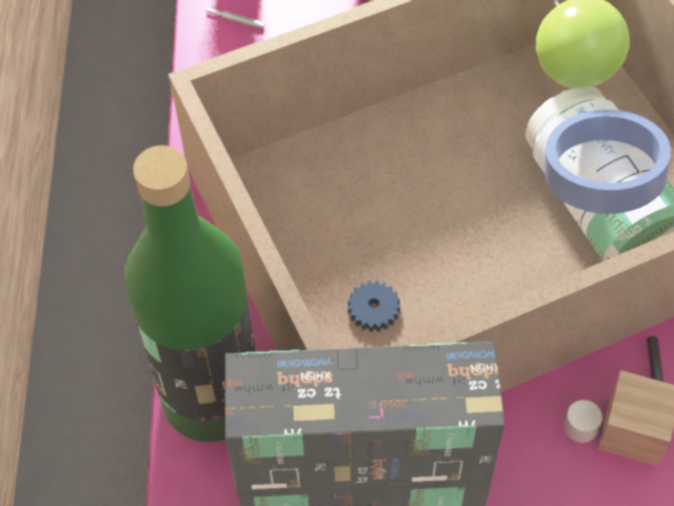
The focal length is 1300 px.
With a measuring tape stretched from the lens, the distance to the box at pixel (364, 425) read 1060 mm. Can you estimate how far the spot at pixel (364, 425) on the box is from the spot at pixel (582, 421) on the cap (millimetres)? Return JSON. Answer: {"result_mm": 349}
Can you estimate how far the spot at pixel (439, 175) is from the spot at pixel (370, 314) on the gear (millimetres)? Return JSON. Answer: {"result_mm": 209}
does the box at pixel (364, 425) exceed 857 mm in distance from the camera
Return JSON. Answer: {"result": true}
